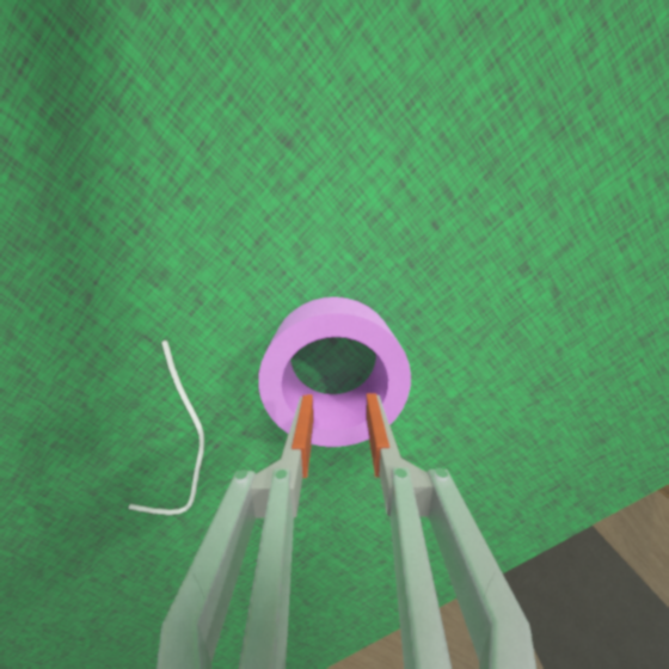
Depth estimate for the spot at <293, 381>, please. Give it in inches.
About 8.8 inches.
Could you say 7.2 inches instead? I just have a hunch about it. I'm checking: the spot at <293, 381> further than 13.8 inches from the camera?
No.
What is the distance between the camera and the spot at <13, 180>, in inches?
About 7.1 inches.
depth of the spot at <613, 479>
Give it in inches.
About 11.6 inches.
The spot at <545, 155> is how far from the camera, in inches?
About 7.3 inches.
